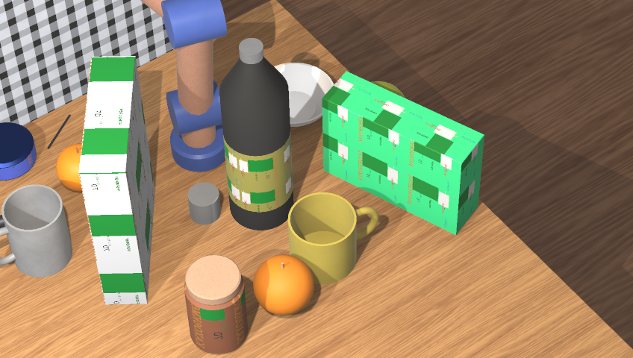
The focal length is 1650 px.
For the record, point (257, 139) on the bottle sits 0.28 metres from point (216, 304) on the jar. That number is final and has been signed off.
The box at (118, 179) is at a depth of 2.49 metres.
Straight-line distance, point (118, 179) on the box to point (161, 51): 1.36 metres.
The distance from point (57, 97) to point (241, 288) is 1.25 metres.
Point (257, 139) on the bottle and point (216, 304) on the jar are 0.28 metres apart.
